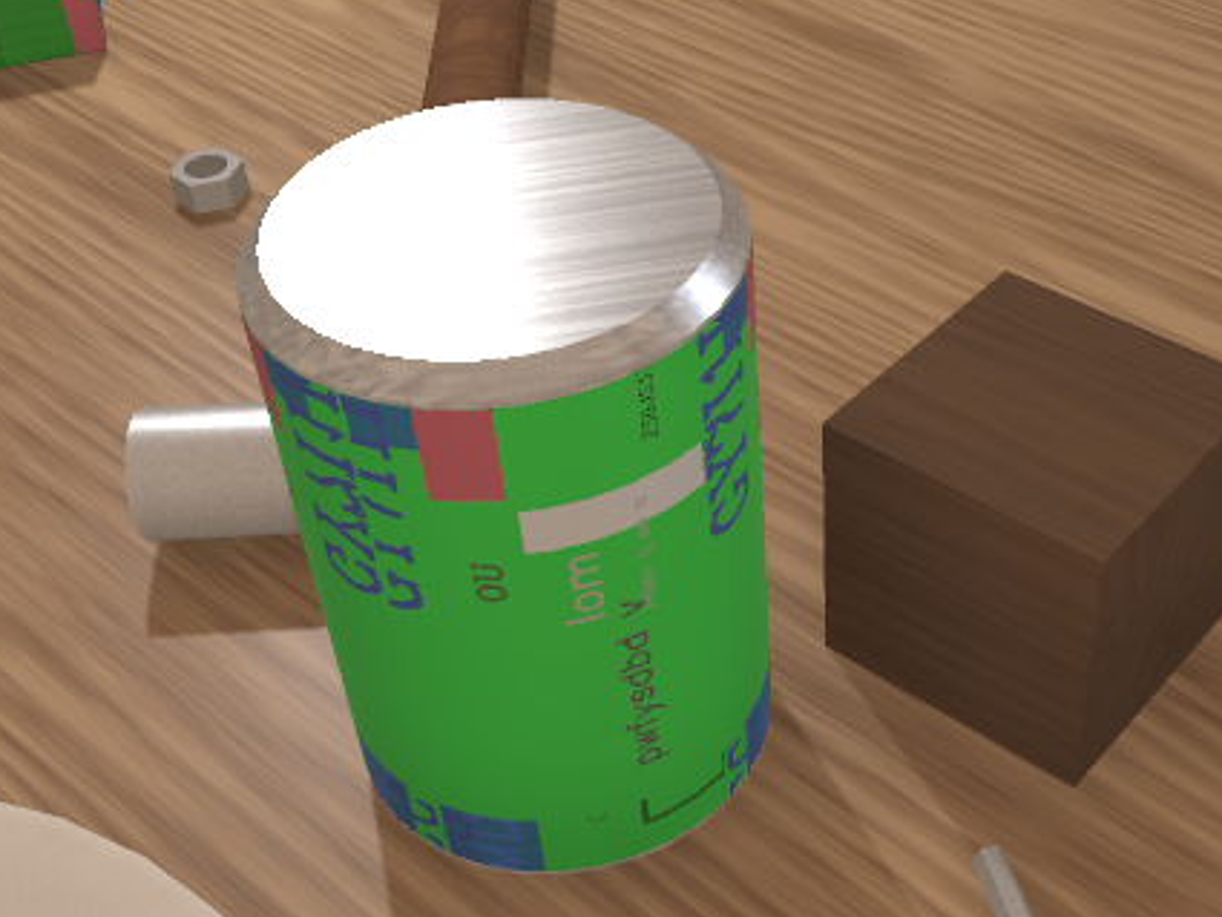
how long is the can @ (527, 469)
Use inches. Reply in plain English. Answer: Approximately 4.9 inches.
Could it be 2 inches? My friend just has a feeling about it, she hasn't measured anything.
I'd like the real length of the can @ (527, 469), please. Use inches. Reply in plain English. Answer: Looks like 4.9 inches.
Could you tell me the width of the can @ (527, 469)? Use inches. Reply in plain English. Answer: Somewhere near 2.7 inches.
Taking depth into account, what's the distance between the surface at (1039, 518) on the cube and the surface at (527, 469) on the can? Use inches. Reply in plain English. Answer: Roughly 3.5 inches in a straight line.
